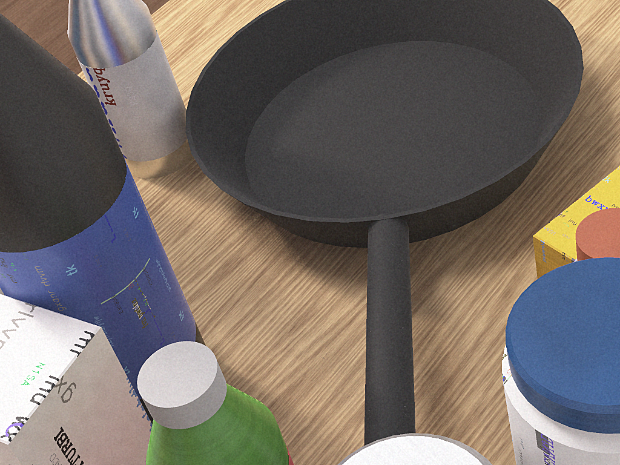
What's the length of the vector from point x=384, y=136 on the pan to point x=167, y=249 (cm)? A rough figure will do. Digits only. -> 15
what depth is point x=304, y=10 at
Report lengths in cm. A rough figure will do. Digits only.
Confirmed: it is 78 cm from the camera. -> 78
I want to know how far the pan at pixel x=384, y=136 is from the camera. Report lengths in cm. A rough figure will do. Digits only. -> 72
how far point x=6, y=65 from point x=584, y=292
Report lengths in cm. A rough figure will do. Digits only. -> 24
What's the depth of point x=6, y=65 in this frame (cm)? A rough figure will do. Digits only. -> 45
